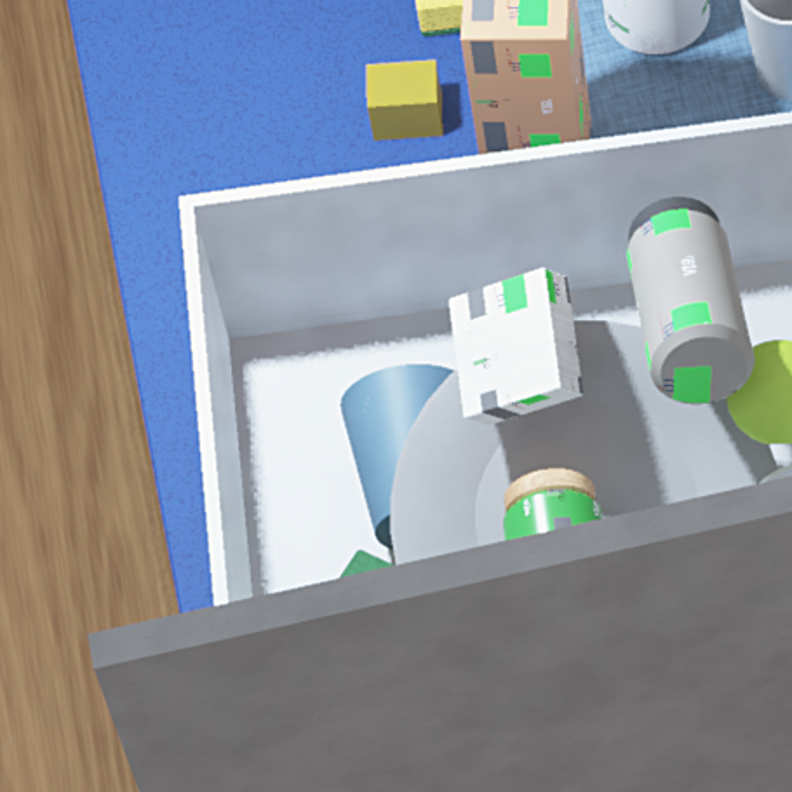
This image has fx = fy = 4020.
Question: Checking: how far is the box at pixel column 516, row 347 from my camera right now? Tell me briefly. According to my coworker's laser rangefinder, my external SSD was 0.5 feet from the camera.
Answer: The z-distance from the camera to the box at pixel column 516, row 347 is 8.5 feet.

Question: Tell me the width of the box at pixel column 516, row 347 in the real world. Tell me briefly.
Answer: The box at pixel column 516, row 347 has a width of 0.3 feet.

